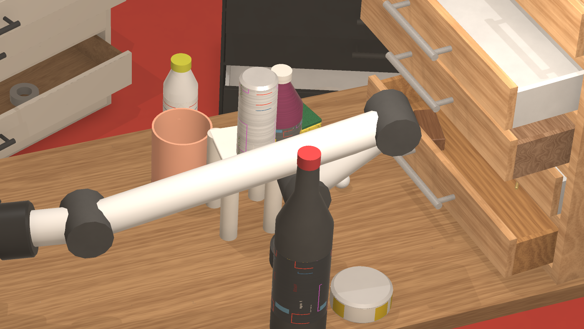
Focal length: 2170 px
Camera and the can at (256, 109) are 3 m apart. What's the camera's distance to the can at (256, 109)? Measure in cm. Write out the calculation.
Distance from the camera = 300.0 cm (given)
No estimate is needed, so the answer is 300.0 cm.
